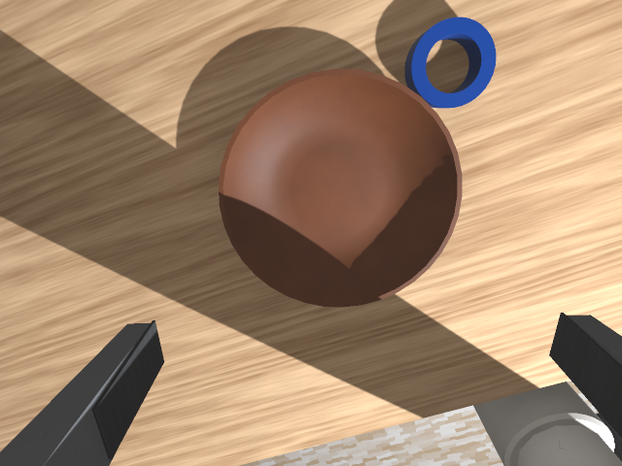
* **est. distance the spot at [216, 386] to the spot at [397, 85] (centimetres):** 27.7
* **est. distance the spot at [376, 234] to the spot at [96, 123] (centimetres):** 20.8
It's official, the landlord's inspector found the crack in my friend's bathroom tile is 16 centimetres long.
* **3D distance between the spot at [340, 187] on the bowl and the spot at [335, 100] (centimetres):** 5.8
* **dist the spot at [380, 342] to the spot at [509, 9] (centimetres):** 24.6
